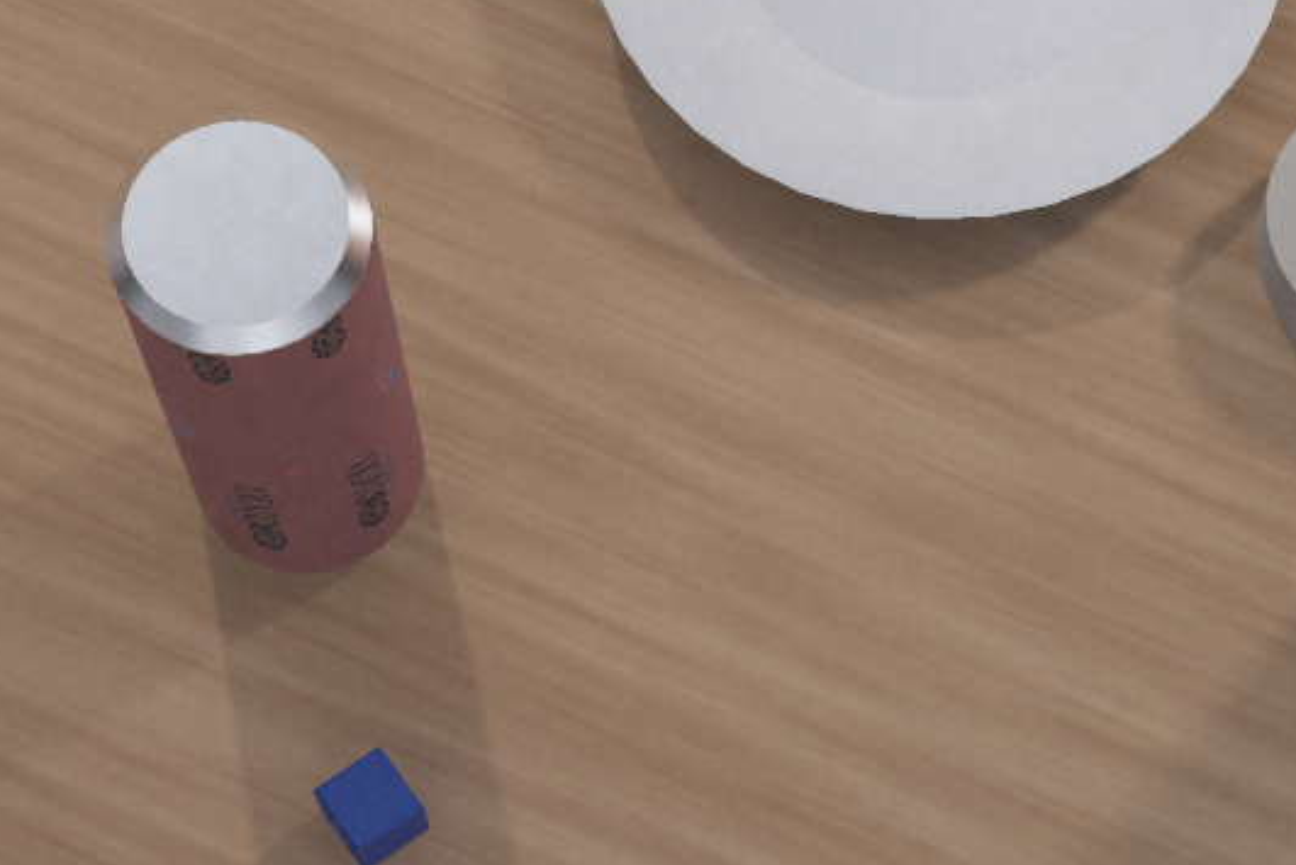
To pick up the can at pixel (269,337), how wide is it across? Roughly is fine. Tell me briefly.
Maybe 0.05 meters.

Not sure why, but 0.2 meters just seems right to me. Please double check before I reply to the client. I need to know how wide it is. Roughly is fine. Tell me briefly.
About 0.05 meters.

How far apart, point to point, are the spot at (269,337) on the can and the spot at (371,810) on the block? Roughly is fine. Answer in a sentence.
My estimate is 0.13 meters.

